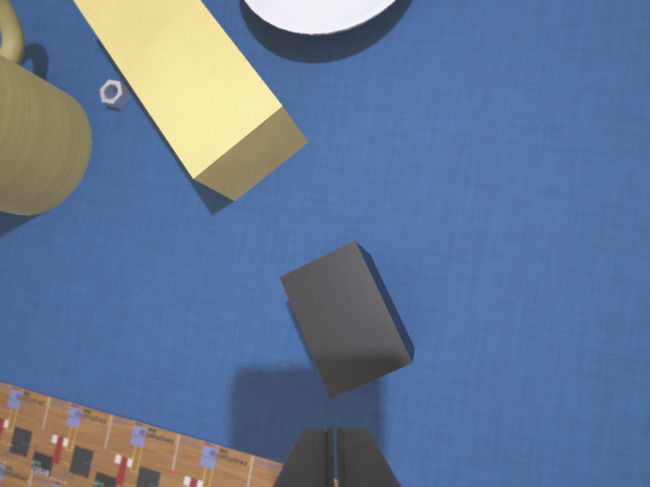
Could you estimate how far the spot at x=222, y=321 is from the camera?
0.21 meters
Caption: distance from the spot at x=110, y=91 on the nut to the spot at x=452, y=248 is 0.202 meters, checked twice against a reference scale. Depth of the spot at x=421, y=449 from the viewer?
0.183 meters
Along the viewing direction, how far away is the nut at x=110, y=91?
0.239 meters
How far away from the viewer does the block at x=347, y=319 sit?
0.149 meters
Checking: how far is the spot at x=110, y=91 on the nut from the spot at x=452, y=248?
0.202 meters
